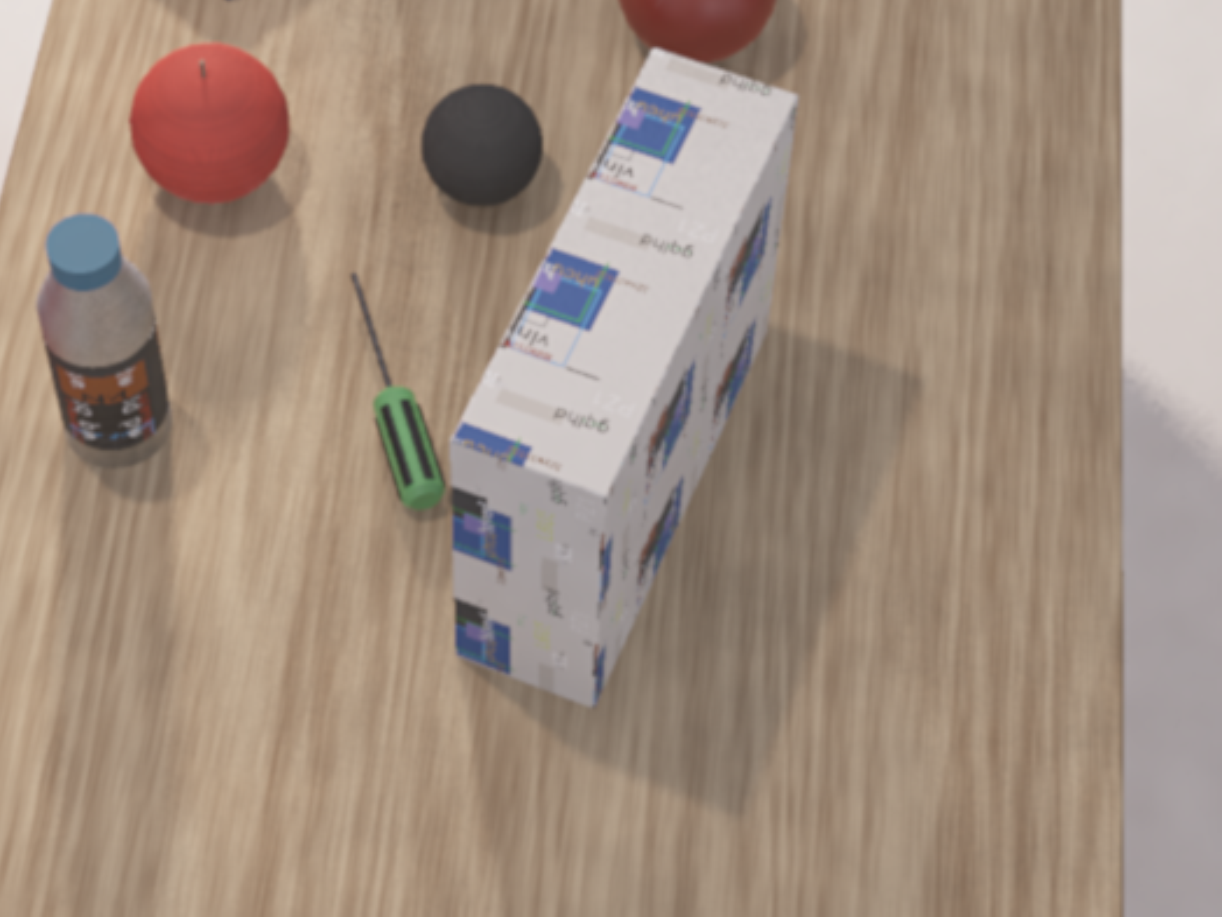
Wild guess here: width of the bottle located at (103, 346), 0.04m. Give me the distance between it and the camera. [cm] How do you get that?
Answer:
Actual size ≈ 4.6 cm
Edge pixels: (47, 351), (157, 329)
Apparent size = sqrt((157 - 47)^2 + (351 - 329)^2) = 112 px
Focal length ≈ 2940 px
Depth = focal length * actual size / apparent size = 2940 * 4.6 / 112 = 120.7 cm
